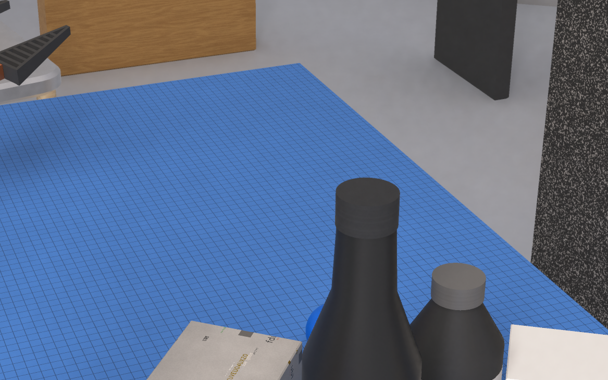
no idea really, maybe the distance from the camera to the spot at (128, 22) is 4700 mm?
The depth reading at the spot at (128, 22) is 3038 mm.
